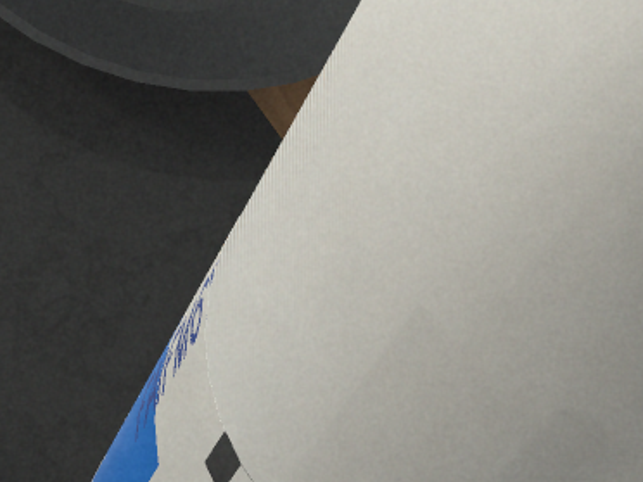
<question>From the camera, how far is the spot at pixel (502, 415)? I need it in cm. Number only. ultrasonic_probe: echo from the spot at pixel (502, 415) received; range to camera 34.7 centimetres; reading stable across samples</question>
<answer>34.7</answer>
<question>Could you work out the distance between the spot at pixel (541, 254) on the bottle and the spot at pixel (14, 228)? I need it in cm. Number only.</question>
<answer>27.8</answer>
